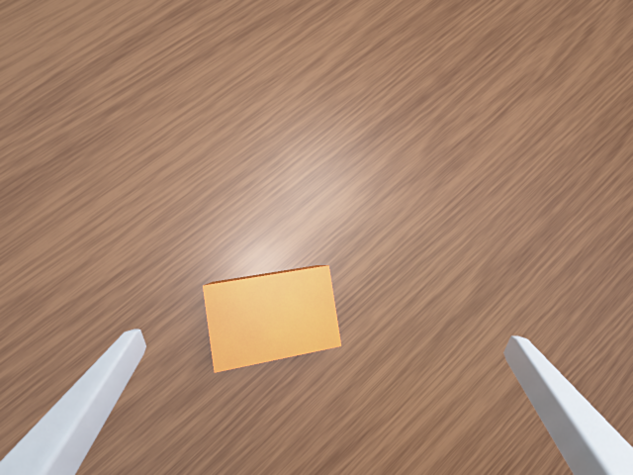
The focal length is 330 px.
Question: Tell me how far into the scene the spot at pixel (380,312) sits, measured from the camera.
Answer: That's 25.4 cm.

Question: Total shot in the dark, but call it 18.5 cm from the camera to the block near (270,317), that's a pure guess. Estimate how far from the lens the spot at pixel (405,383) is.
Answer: That's 25.3 cm.

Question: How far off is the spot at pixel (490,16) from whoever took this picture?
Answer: The camera is 29.4 cm from the spot at pixel (490,16).

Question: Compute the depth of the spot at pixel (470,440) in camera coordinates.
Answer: 25.9 cm, roughly.

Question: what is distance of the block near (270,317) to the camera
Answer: Close to 19.9 cm.

